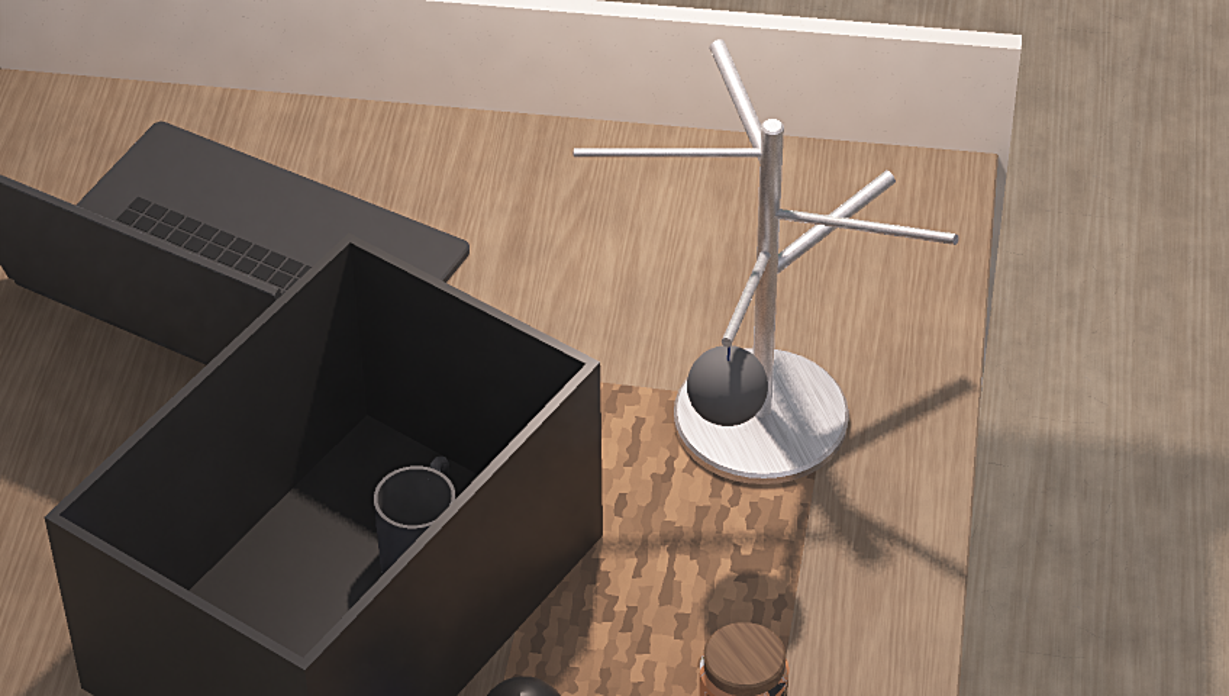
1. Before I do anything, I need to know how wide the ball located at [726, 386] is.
6 cm
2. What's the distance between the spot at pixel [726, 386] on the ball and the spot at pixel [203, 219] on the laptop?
65 cm
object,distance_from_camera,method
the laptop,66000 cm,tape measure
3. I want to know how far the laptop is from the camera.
It looks closer to 296 cm, so I'd double-check that 66000 cm.
